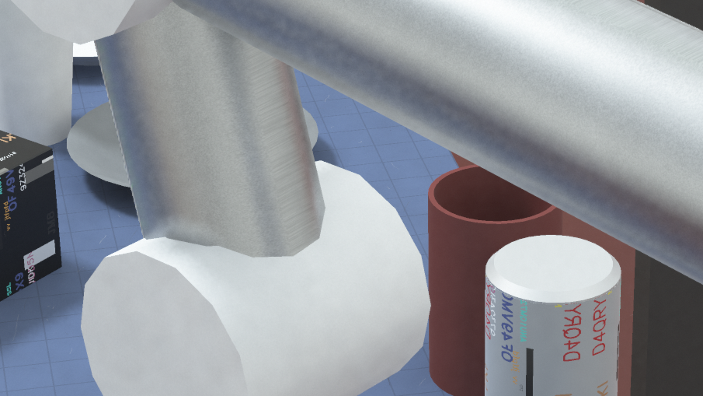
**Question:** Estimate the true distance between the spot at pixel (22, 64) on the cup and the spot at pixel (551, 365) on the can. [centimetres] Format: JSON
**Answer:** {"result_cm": 52}

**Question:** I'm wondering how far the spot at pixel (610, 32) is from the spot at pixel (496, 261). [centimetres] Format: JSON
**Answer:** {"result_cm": 39}

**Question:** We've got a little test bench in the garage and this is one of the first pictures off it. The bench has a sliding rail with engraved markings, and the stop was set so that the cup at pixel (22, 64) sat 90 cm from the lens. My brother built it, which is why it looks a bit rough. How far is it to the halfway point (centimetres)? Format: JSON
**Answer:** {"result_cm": 45}

